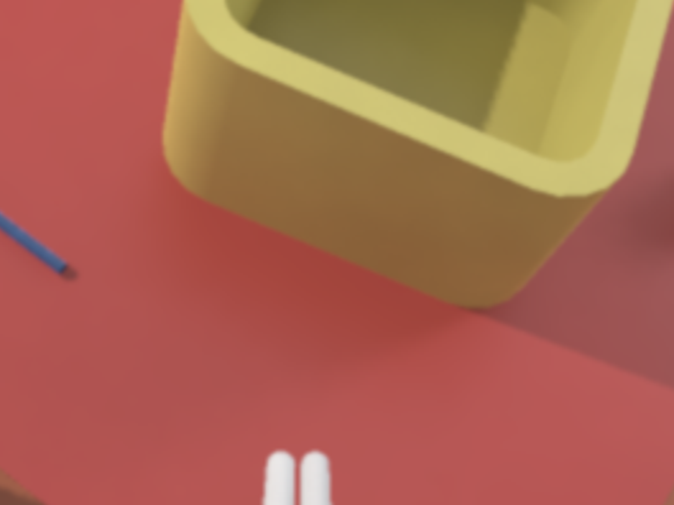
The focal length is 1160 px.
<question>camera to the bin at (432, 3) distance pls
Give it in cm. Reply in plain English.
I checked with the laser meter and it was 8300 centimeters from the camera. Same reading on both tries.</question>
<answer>I think there's been a mix-up: it looks like 32.5 centimeters, not 8300 centimeters.</answer>
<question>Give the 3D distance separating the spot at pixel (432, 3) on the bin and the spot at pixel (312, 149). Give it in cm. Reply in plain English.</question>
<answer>About 9.4 centimeters, straight-line.</answer>
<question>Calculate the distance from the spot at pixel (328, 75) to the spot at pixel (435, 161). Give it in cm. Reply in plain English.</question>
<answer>The distance is about 2.8 centimeters.</answer>
